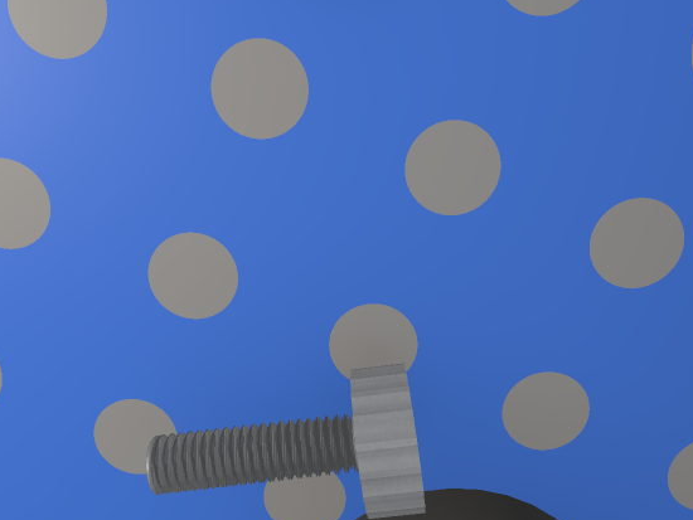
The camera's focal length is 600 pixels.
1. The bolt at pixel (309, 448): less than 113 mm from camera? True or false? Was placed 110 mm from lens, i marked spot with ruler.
true
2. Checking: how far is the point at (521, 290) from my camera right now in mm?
120
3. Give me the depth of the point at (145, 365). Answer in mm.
125
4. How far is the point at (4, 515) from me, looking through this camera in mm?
135
